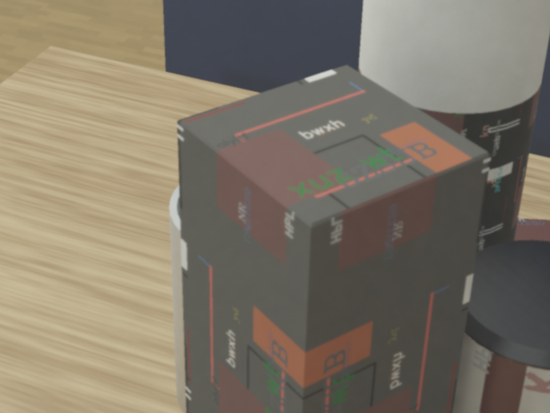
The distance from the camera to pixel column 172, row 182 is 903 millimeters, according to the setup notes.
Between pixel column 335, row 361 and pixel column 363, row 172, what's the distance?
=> It comes to 81 millimeters.
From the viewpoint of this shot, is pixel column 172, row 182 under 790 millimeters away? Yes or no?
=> no
